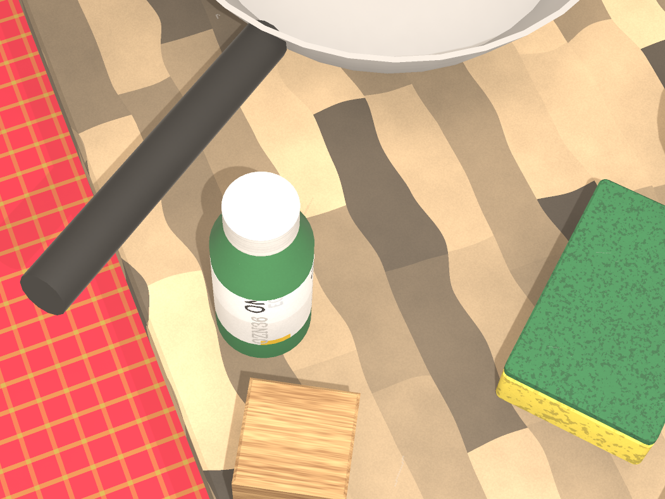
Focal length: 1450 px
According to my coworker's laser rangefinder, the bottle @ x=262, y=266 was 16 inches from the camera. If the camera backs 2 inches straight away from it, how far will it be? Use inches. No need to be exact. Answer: 18 inches
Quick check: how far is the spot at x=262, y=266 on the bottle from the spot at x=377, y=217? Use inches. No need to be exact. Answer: 3 inches
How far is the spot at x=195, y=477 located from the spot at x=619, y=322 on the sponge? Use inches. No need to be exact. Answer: 24 inches
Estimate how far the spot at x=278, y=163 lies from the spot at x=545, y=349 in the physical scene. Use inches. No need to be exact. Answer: 5 inches
